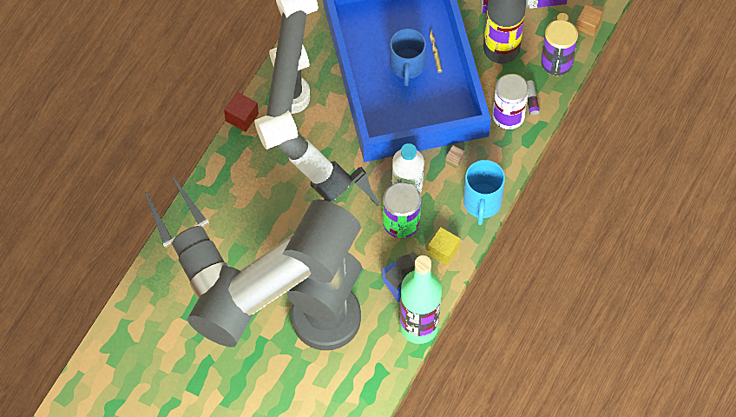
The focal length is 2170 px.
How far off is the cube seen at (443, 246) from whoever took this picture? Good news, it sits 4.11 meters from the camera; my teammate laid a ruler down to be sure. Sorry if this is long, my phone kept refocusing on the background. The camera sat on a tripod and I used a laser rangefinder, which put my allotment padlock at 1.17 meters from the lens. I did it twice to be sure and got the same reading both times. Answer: 4.11 meters
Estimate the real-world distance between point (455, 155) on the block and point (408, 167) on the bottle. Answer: 0.15 meters
